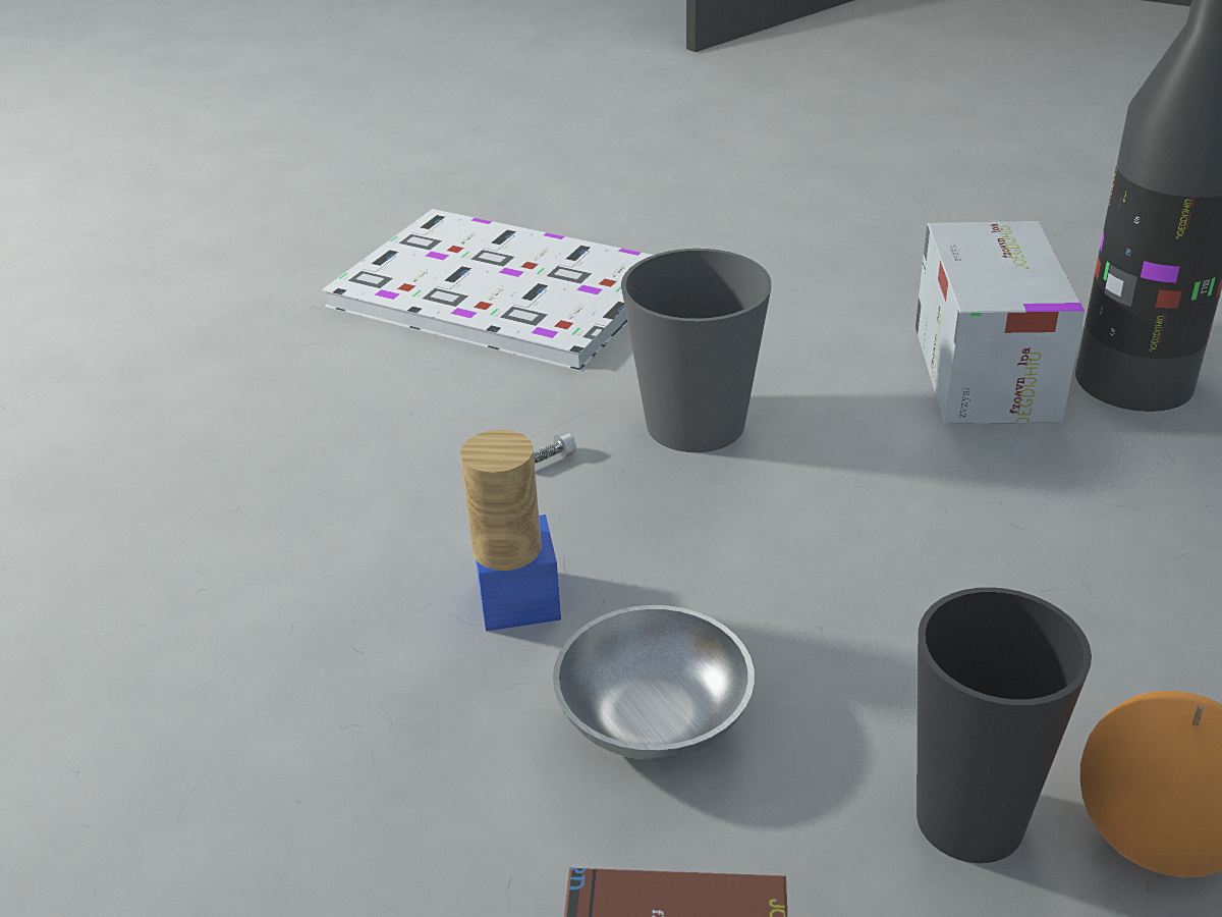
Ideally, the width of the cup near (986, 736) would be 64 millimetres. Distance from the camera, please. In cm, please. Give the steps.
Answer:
True size ≈ 5.9 cm
Opposite edges: (918, 724), (1066, 725)
Size in the image = √((1066 - 918)² + (725 - 724)²) = 148 px
Focal length ≈ 1340 px
Distance from the camera = focal length · true size / size in the image = 1340 · 5.9 / 148 = 53.4 cm
